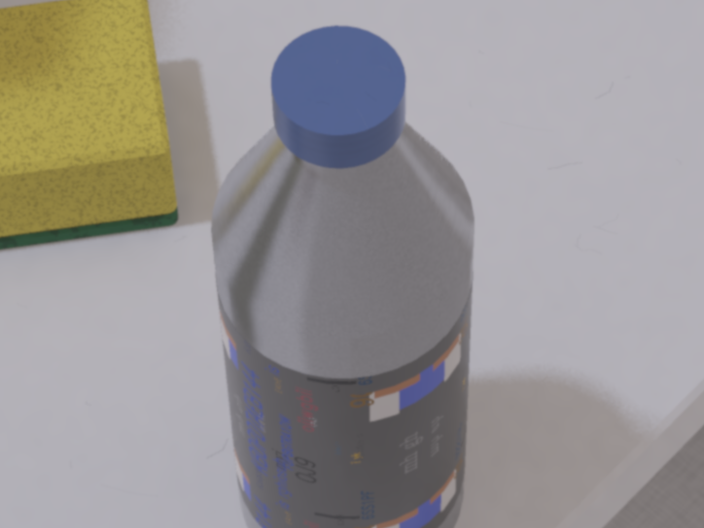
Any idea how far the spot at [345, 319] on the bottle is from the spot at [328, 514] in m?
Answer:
0.096 m
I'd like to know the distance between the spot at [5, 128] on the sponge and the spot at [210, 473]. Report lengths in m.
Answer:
0.115 m
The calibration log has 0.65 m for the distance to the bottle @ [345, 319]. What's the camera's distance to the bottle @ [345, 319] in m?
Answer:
0.65 m
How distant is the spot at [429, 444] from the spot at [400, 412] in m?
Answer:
0.027 m
